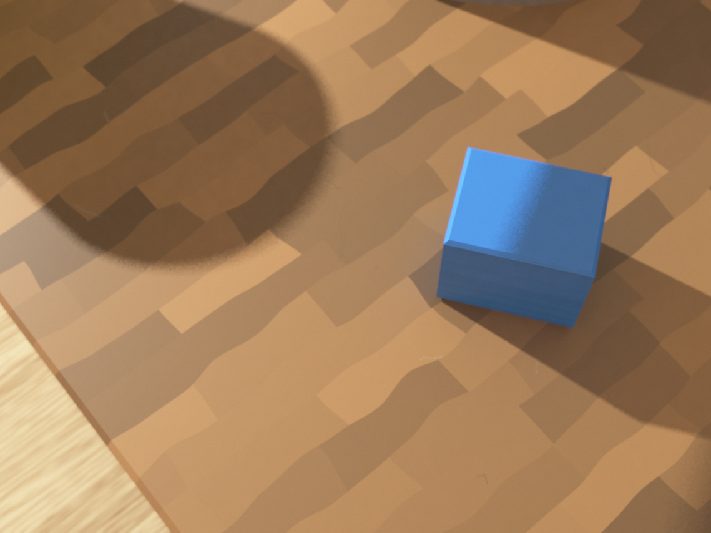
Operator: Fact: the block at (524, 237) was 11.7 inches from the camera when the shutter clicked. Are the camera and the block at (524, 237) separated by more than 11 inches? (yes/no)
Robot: Yes.
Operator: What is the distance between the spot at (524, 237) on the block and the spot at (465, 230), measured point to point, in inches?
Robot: It comes to 0.7 inches.
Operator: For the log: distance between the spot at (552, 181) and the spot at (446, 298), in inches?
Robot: It comes to 2 inches.
